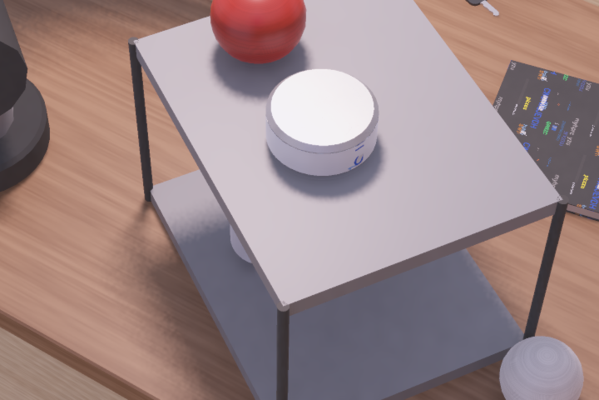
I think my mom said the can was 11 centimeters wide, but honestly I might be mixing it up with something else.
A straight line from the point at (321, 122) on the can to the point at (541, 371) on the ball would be 26.9 centimeters long.
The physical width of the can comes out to 8.3 centimeters.
